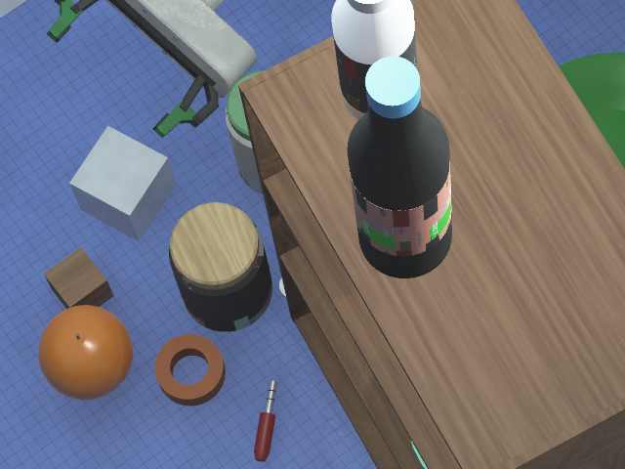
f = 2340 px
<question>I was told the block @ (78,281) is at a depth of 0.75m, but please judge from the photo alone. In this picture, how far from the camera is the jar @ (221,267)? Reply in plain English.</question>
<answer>It's 1.88m away.</answer>
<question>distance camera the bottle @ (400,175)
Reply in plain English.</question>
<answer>About 1.35m from the camera.</answer>
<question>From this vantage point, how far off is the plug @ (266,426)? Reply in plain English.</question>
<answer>About 1.93m.</answer>
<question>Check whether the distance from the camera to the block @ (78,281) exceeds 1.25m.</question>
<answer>Yes</answer>
